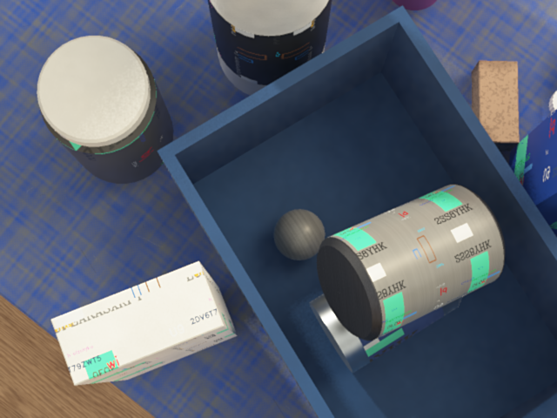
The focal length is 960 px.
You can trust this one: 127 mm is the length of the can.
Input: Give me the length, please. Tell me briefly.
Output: The answer is 127 mm.
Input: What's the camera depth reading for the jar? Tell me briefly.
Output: Depth: 645 mm.
